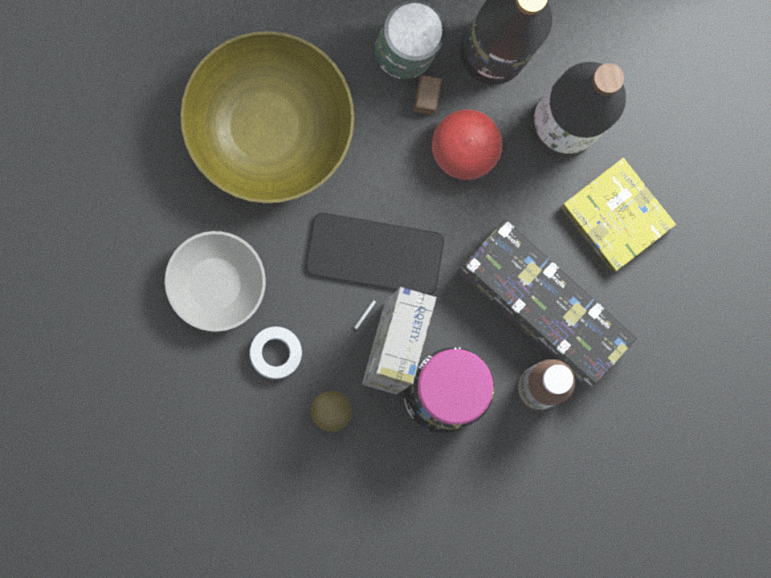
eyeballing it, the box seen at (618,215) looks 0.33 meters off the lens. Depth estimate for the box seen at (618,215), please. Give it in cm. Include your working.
Actual size: about 8.8 cm
Edge pixels: (586, 240), (648, 191)
Apparent size = sqrt((648 - 586)^2 + (240 - 191)^2) = 79 px
Focal length: about 2810 px
Distance = focal length * actual size / apparent size = 2810 * 8.8 / 79 = 313.0 cm
